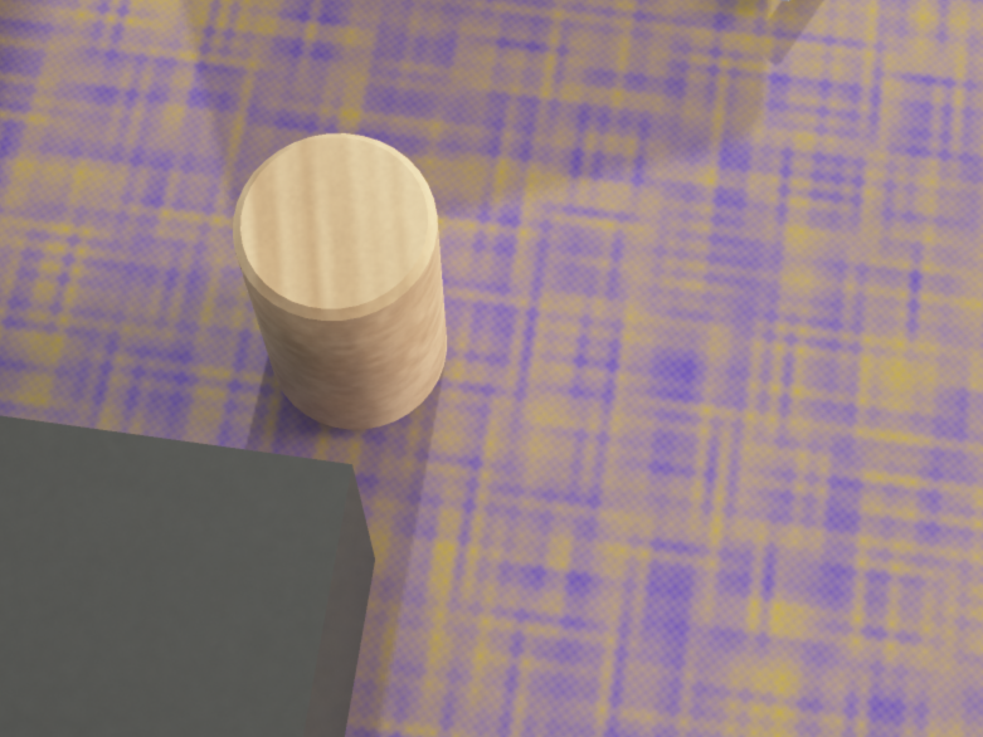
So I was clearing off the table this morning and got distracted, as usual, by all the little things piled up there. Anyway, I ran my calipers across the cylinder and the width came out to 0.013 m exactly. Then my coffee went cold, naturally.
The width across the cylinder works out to 0.013 m.
